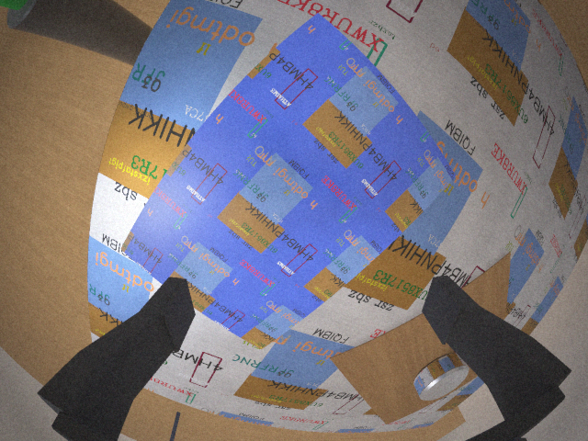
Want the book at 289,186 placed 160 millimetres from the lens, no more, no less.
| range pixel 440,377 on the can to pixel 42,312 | 2554 millimetres |
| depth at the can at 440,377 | 238 millimetres |
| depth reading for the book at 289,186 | 165 millimetres |
